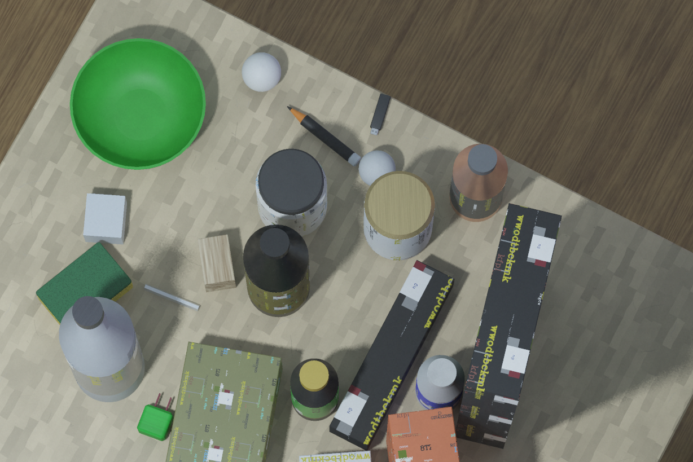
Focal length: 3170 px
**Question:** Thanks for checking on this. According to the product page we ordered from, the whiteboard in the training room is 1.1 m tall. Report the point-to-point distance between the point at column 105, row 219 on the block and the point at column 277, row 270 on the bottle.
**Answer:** 0.25 m

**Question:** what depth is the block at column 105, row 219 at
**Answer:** 3.39 m

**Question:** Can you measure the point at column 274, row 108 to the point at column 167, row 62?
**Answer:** 0.13 m

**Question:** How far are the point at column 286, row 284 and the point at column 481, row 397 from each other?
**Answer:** 0.26 m

